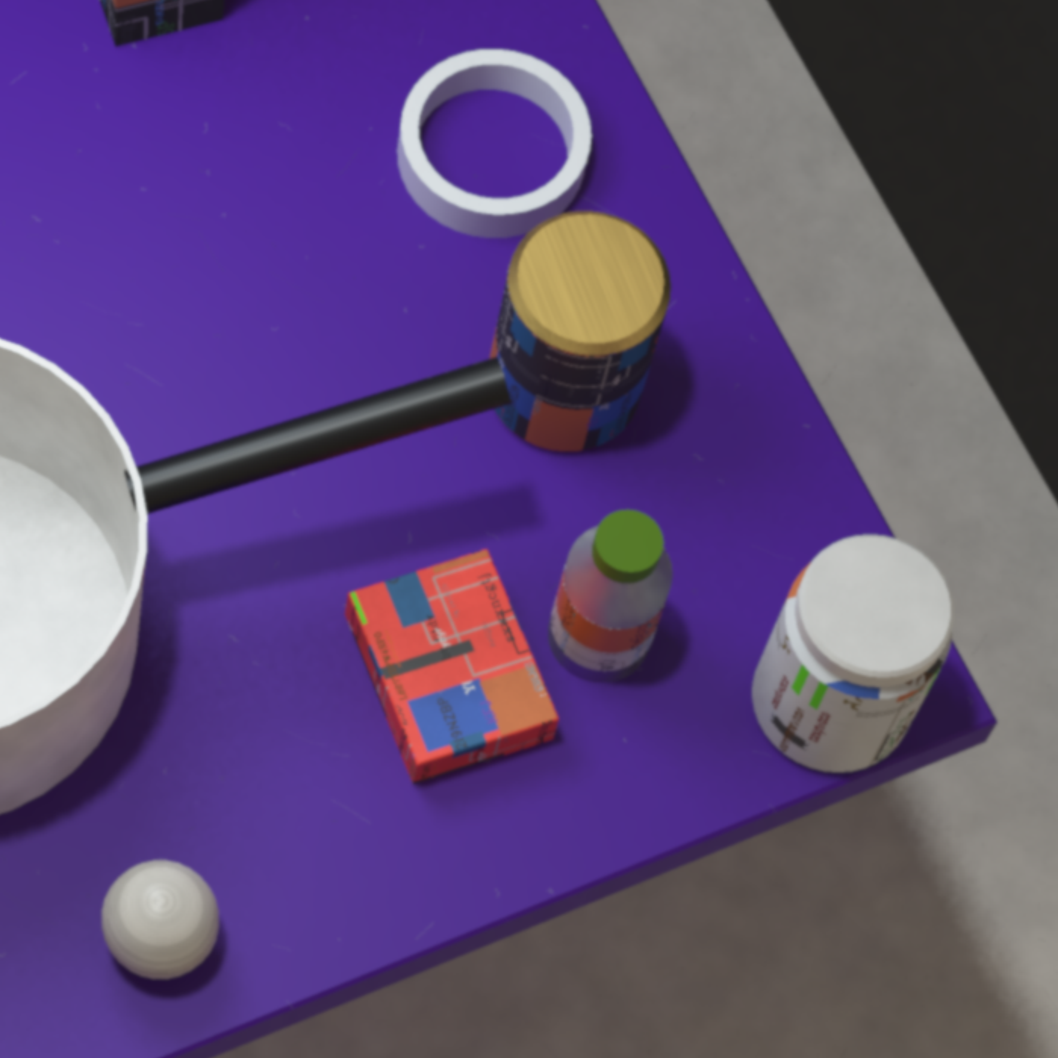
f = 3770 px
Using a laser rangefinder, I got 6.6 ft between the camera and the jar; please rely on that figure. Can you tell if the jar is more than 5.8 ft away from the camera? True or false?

True

